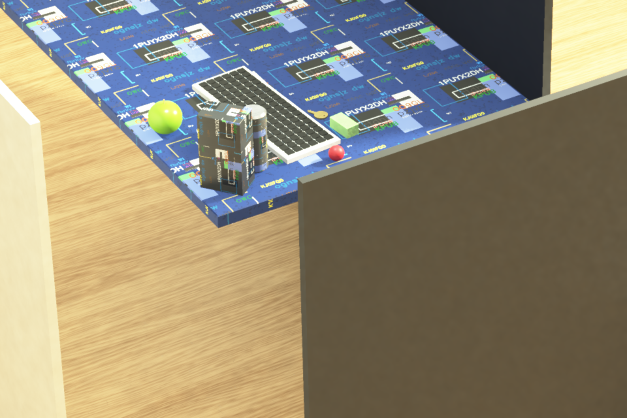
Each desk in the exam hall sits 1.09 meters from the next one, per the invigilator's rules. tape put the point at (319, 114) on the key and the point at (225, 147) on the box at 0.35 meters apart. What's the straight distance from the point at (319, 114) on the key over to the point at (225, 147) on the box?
According to the information above, 0.35 meters.

